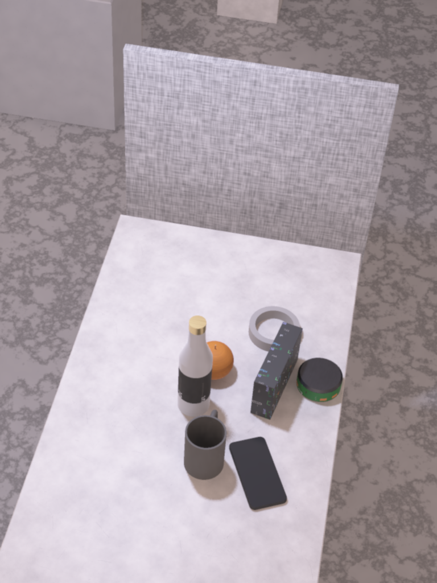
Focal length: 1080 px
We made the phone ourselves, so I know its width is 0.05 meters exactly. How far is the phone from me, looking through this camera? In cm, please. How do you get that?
Actual span = 5.0 cm, as given
Endpoints: (239, 479), (275, 467)
Apparent span = √((275 − 239)² + (479 − 467)²) = 38 px
Distance from the camera = focal length × actual span ÷ apparent span = 1080 × 5.0 ÷ 38 = 142.1 cm
